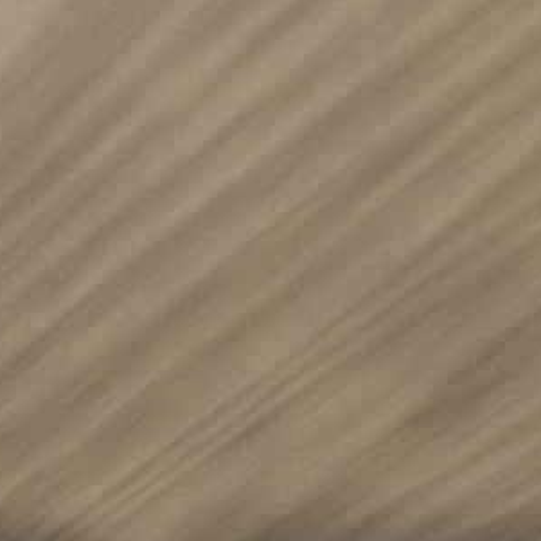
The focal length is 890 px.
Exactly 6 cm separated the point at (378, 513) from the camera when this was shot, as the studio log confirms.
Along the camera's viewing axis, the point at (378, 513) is 6 cm out.
